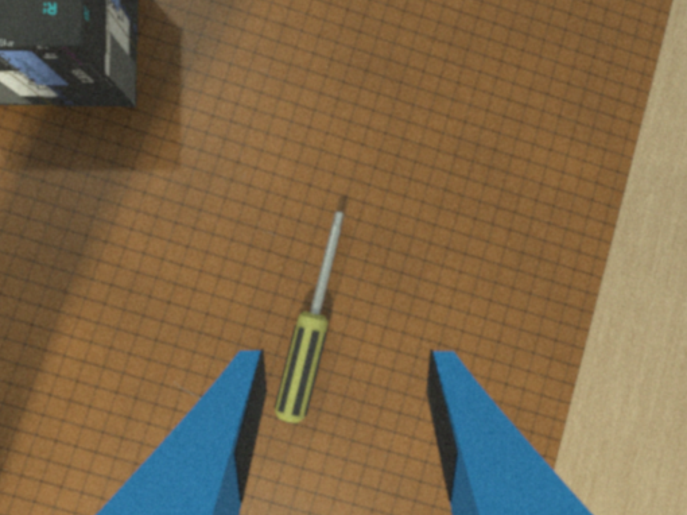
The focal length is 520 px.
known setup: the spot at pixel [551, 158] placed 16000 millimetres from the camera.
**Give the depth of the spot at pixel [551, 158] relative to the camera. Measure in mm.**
I think there's been a mix-up: it looks like 361 millimetres, not 16000 millimetres.

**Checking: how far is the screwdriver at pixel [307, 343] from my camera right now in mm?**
Close to 321 millimetres.

